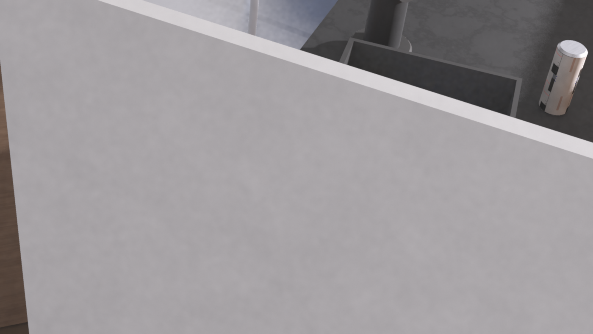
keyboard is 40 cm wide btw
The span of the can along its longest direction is 14 cm.
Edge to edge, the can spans 5 cm.
